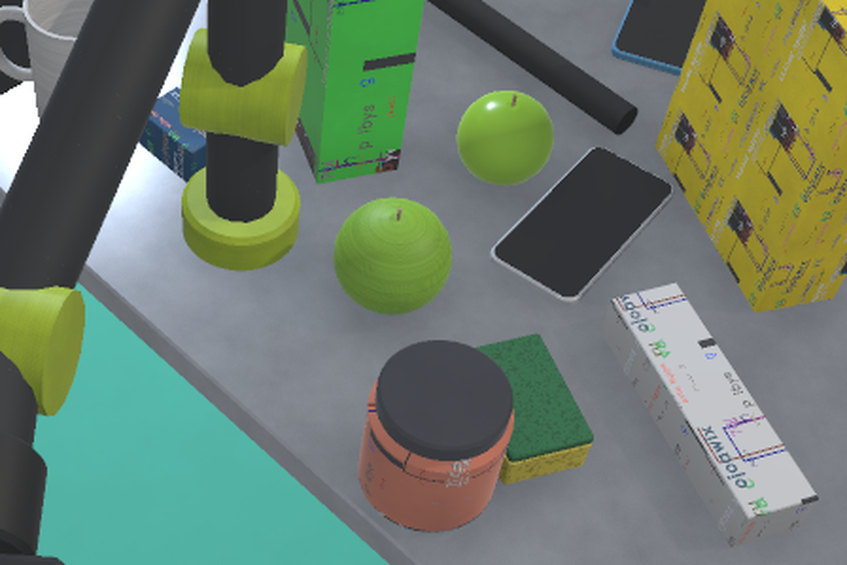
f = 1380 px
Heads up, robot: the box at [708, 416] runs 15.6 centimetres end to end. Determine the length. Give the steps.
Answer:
Actual size = 15.6 cm (given)
No estimate is needed, so the answer is 15.6 cm.
